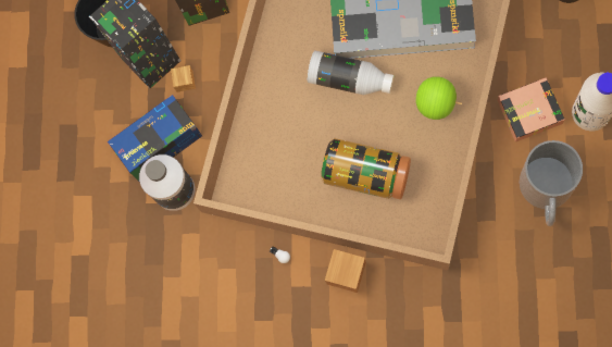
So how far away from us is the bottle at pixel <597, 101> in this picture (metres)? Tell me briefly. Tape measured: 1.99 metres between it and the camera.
Based on your figure, 1.99 metres.

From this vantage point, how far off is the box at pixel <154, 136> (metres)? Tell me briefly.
2.11 metres from the camera.

